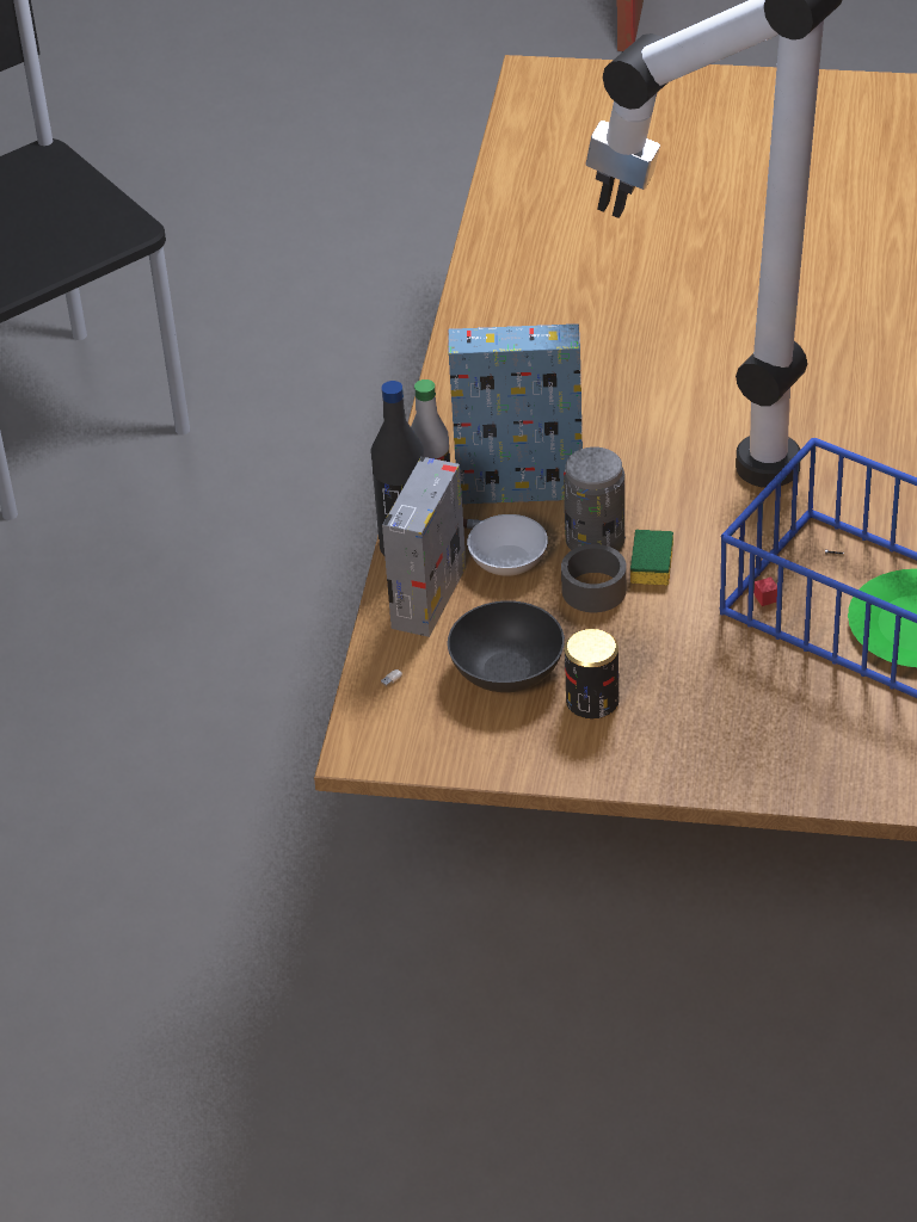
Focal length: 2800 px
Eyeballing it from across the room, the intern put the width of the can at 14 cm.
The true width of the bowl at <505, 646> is 16 cm.
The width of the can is 7 cm.
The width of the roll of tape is 9 cm.
